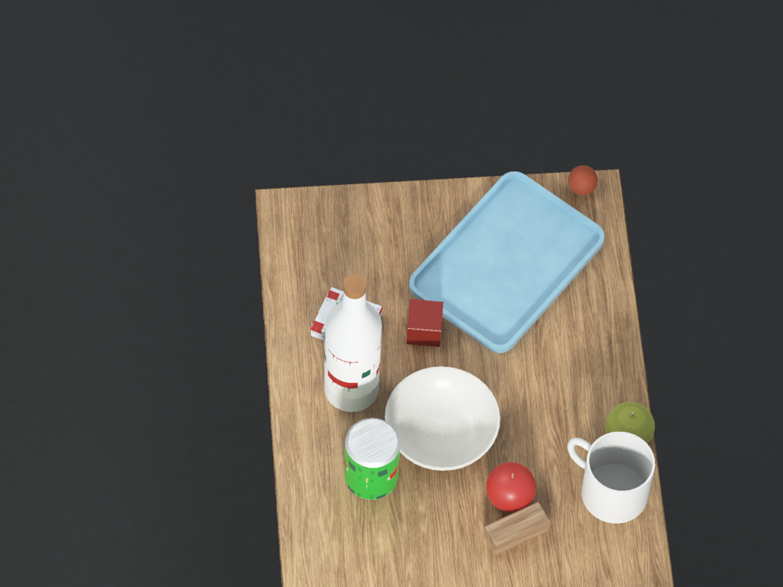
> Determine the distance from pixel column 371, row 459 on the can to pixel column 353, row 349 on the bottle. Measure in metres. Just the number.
0.15
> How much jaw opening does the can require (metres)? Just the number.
0.07
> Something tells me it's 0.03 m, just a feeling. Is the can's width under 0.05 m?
Nope
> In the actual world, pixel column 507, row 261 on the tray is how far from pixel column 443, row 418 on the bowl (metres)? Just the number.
0.27
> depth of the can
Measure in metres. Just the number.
4.42
